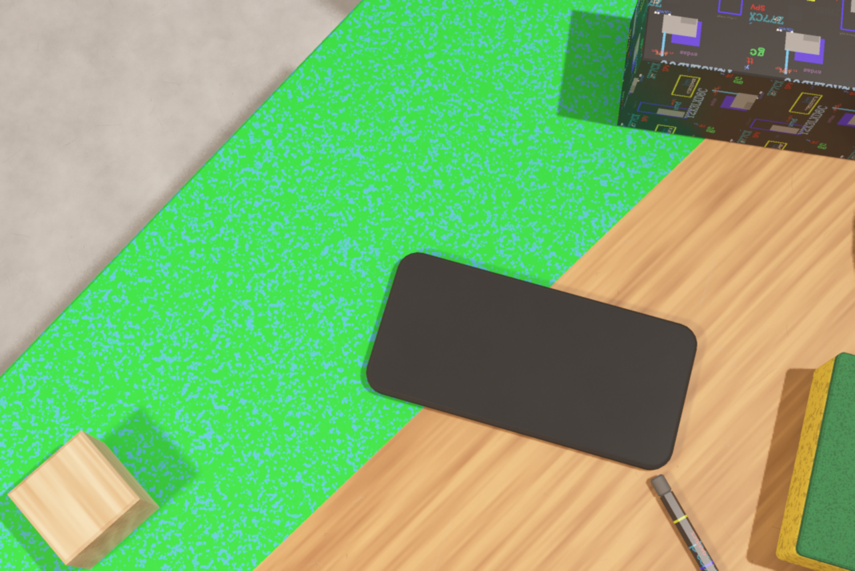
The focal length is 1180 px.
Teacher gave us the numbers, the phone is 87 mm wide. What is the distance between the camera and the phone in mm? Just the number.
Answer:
682
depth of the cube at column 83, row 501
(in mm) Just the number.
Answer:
622
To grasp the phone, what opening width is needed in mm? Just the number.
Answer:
87
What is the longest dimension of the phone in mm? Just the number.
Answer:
180
